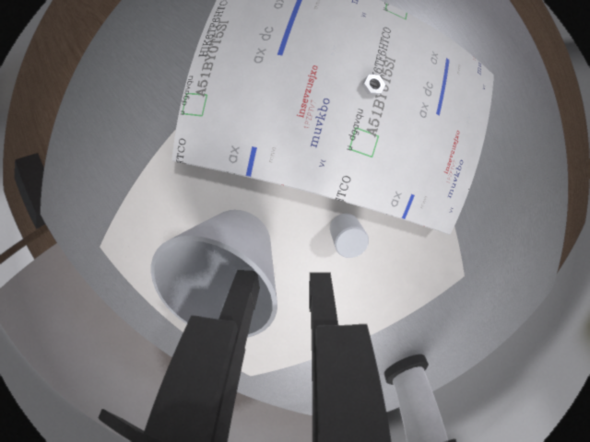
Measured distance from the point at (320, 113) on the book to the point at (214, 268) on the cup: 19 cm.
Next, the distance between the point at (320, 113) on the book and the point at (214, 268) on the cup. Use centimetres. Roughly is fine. 19 cm.
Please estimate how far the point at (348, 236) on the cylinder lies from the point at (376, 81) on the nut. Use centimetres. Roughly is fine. 14 cm.
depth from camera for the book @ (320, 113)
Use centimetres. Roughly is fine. 15 cm.
